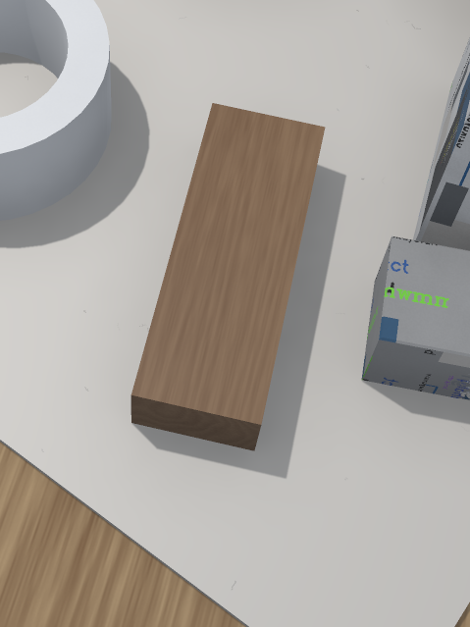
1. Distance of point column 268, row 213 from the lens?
18 inches
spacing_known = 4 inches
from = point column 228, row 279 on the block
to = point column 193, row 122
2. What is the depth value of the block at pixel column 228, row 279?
18 inches
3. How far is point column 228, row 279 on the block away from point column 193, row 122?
4 inches
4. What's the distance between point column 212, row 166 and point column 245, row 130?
1 inch
